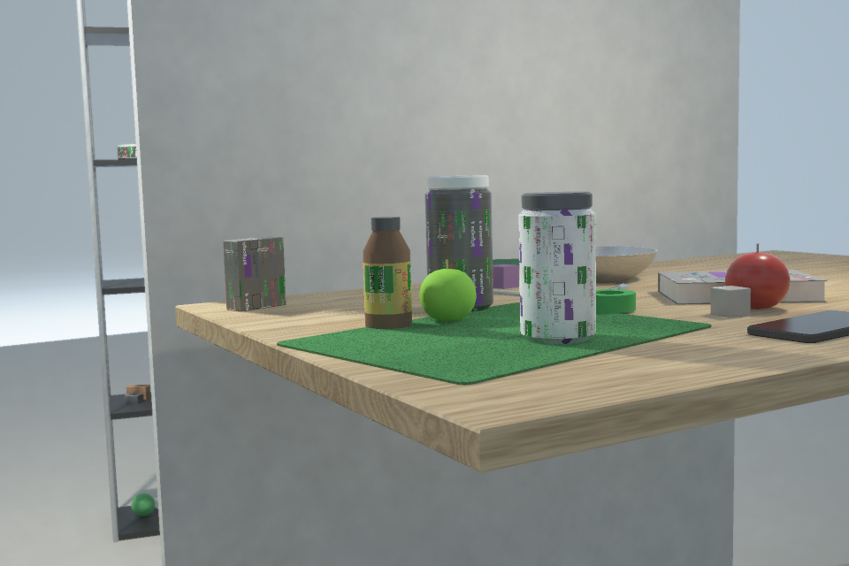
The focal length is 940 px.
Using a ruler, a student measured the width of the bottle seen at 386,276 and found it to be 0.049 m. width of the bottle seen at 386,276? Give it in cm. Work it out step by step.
True size = 4.9 cm (from the question)
So the width is 4.9 cm.
